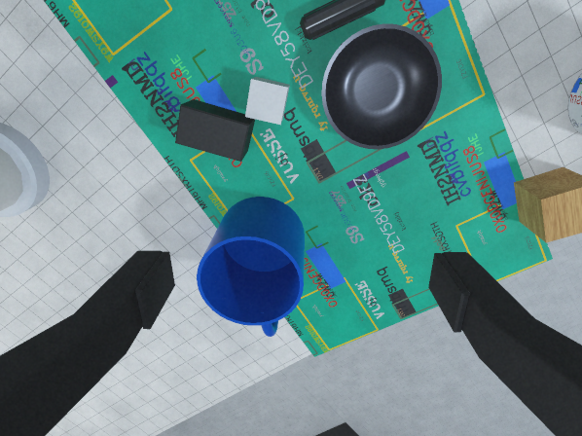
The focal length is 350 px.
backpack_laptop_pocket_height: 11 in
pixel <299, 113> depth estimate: 12 in
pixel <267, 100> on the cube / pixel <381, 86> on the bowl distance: 4 in
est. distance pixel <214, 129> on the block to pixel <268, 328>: 7 in
